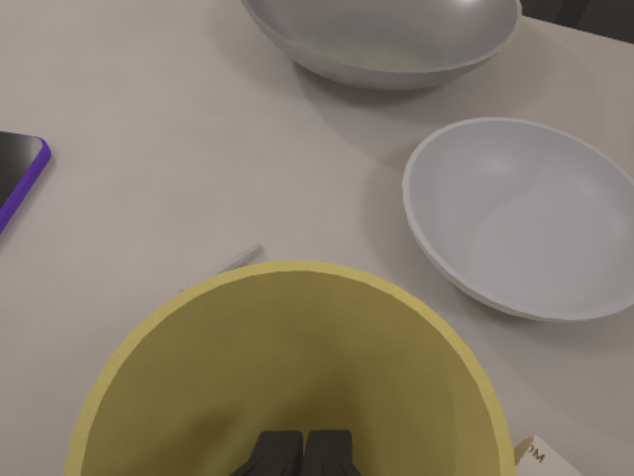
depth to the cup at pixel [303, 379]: 15.2 cm.
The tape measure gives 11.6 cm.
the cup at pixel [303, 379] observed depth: 11.6 cm.
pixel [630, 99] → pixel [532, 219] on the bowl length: 11.9 cm.
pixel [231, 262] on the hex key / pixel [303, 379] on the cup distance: 7.3 cm.
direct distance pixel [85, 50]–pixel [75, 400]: 18.1 cm.
